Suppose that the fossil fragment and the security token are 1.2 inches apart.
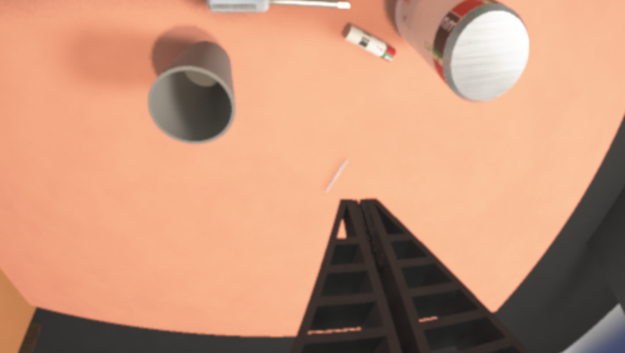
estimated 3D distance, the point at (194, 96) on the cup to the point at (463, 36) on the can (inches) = 9
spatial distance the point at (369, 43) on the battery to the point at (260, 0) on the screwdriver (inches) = 4.1
